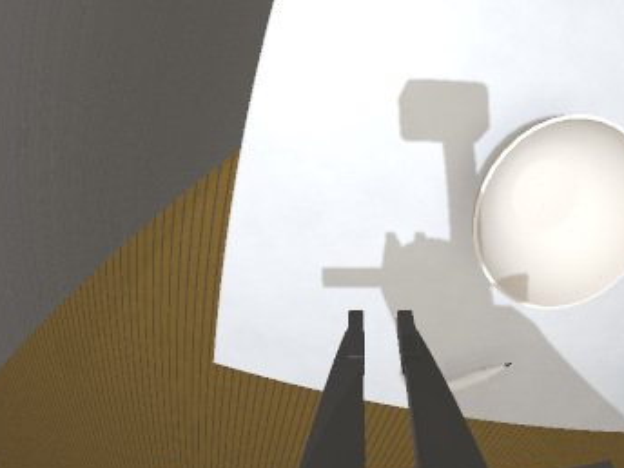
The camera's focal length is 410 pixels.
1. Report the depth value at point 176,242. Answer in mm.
1518 mm
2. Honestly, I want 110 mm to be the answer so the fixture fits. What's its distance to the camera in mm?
1518 mm
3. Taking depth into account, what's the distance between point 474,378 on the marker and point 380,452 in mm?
1765 mm
